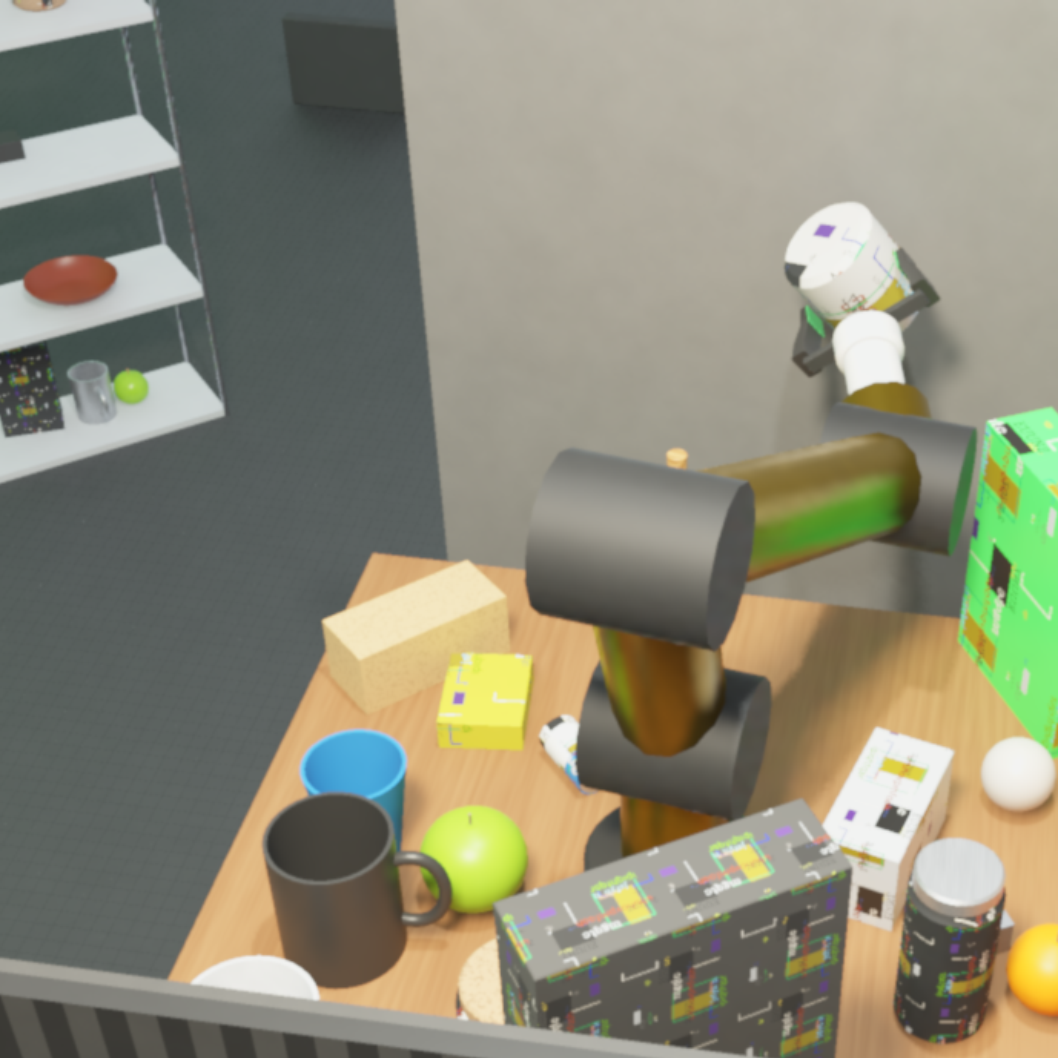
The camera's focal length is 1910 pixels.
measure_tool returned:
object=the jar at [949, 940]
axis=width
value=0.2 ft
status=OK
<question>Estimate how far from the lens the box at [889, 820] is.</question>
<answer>4.3 ft.</answer>
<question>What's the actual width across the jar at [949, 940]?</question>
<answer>It's 0.2 ft, as stated.</answer>
